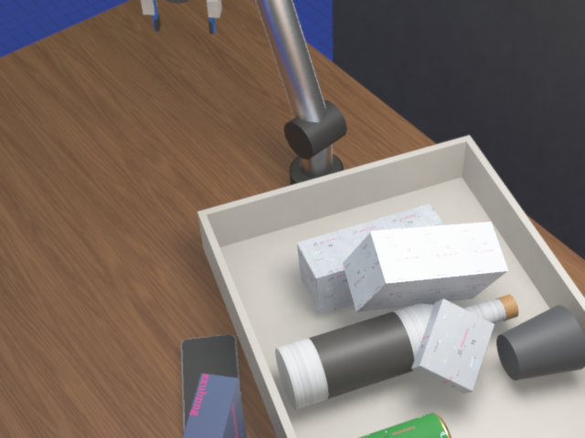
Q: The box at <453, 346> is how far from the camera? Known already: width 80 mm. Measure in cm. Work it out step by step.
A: Actual size ≈ 8.0 cm (given)
Edge pixels: (423, 335), (483, 357)
Apparent size = √((483 - 423)² + (357 - 335)²) = 64 px
Focal length ≈ 1000 px
Depth = focal length × actual size / apparent size = 1000 × 8.0 / 64 = 125.0 cm
